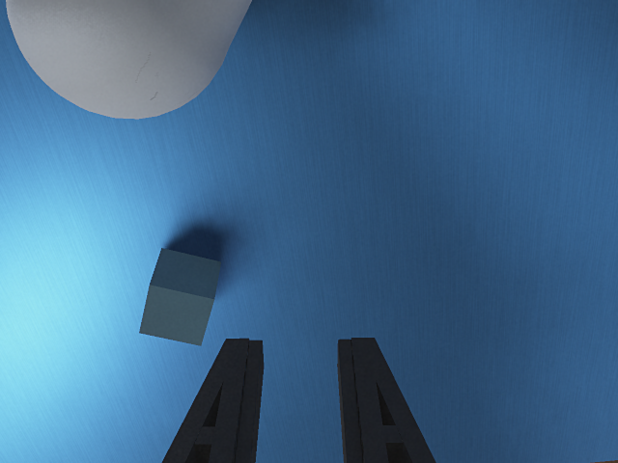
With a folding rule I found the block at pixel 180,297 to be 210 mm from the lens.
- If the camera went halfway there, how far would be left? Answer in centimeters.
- 10.5 cm
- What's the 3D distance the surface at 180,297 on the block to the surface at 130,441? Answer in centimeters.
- about 11.3 cm
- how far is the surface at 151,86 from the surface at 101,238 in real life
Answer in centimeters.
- about 9.8 cm
